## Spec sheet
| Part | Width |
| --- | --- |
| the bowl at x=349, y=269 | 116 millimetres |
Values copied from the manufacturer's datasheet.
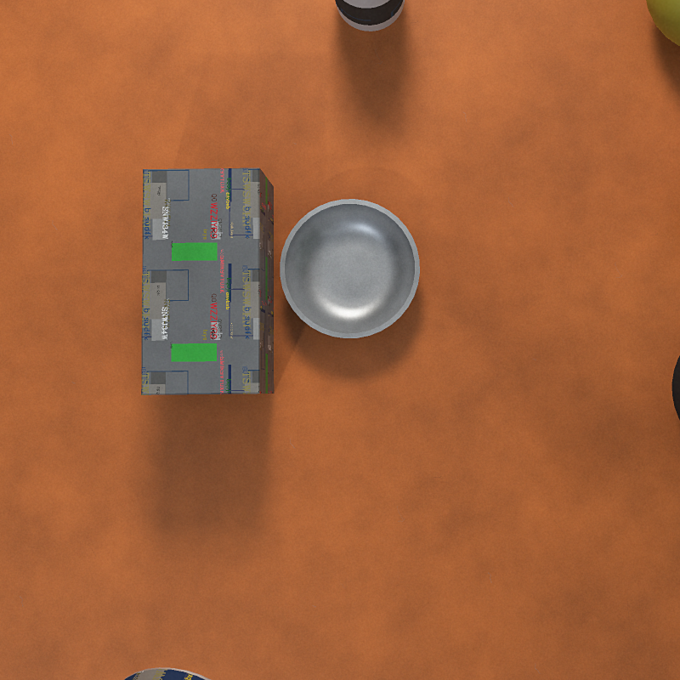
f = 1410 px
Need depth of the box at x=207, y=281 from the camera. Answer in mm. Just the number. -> 1095
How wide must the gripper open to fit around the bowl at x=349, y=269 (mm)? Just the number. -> 116
